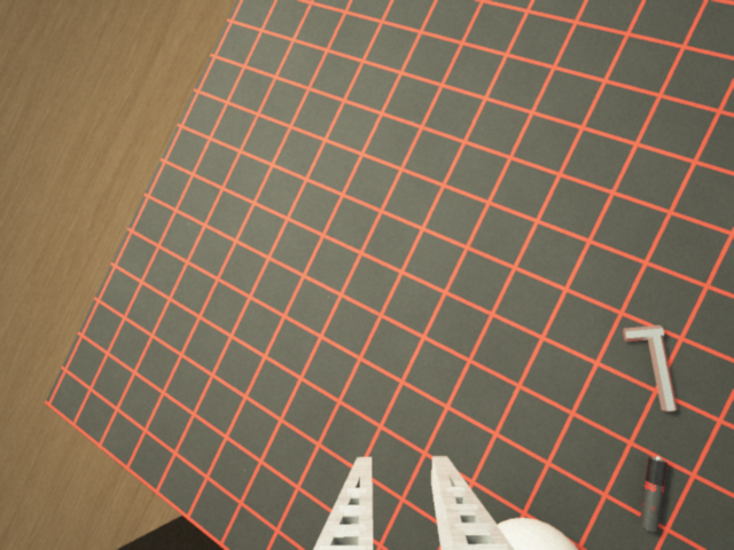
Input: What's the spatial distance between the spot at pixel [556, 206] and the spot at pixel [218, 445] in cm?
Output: Approx. 34.3 centimetres.
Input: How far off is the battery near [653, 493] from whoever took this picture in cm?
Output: Approx. 29.3 centimetres.
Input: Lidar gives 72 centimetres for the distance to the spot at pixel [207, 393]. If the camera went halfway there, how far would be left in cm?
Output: 36 centimetres.
